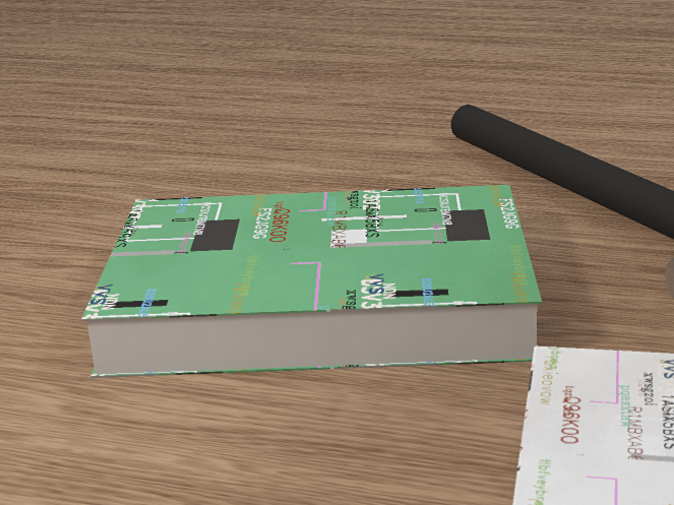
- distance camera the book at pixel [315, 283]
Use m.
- 0.588 m
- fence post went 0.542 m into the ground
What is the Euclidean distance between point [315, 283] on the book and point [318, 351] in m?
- 0.034 m
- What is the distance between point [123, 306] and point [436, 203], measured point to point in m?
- 0.188 m
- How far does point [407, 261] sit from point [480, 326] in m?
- 0.058 m
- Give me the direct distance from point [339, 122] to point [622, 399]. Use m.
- 0.532 m
